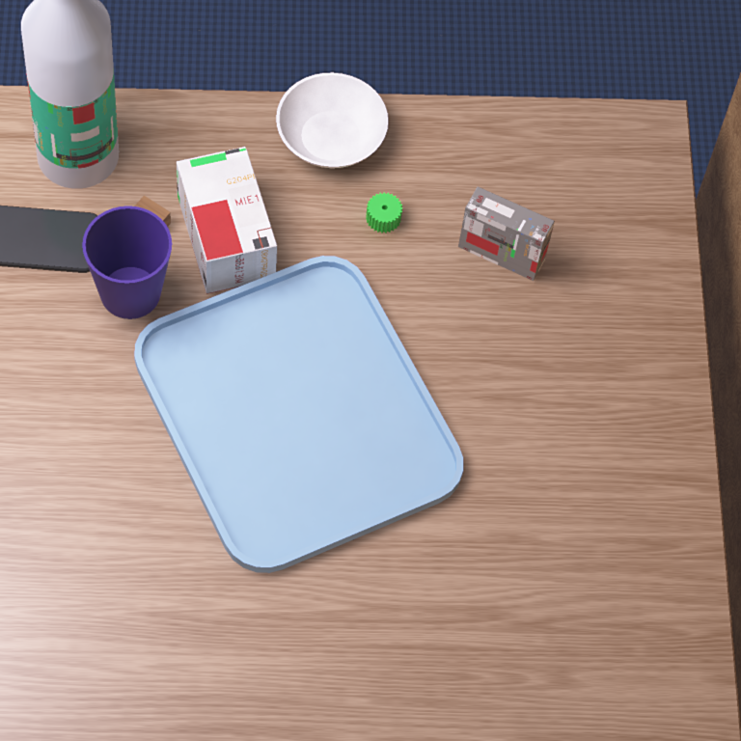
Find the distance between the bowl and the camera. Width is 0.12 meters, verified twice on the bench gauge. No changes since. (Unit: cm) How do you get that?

True size = 12.0 cm (your figure)
Edge pixels: (277, 120), (387, 120)
Size in pixels = 387 - 277 = 110 px
Focal length ≈ 2310 px
Depth = focal length × true size / size in pixels = 2310 × 12.0 / 110 = 252.0 cm
